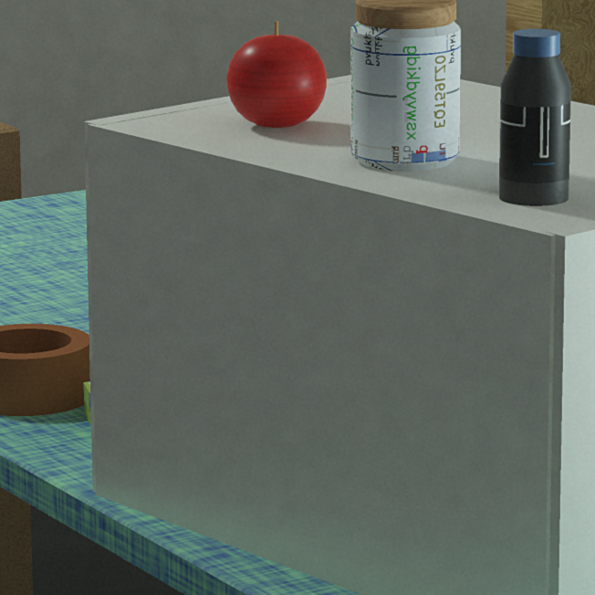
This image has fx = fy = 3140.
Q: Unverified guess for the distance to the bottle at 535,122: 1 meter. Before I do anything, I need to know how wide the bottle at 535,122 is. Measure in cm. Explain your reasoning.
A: Depth ≈ 200.1 cm
Edge pixels: (500, 117), (570, 118)
Span in the image = sqrt((570 - 500)^2 + (118 - 117)^2) = 70 px
True span = depth * span in the image / focal length = 200.1 * 70 / 3140 = 4.5 cm
